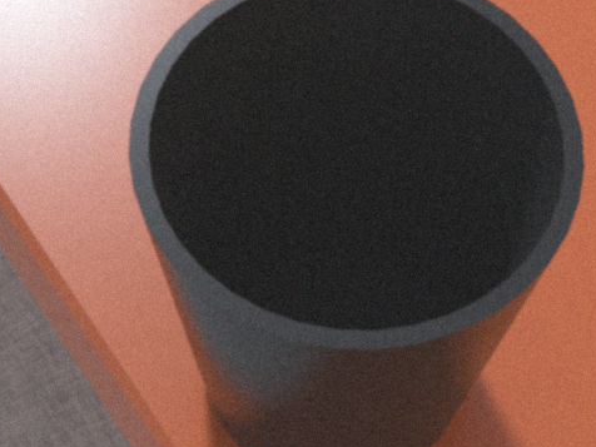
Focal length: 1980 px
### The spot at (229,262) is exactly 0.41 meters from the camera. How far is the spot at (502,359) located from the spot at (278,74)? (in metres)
0.087

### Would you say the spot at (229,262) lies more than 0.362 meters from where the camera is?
Yes

